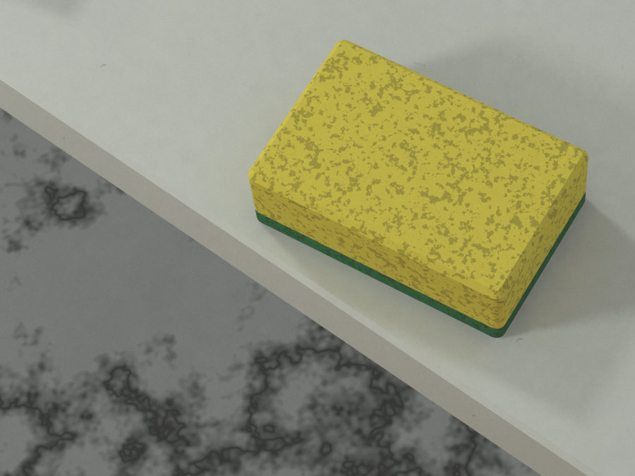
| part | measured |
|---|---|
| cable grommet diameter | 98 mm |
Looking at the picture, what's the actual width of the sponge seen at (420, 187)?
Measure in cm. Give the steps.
Distance from the camera: about 74.6 cm
Edges: (371, 277), (462, 94)
Apparent size = sqrt((462 - 371)^2 + (277 - 94)^2) = 204 px
Focal length: about 2210 px
Real size = distance from the camera * apparent size / focal length = 74.6 * 204 / 2210 = 6.9 cm
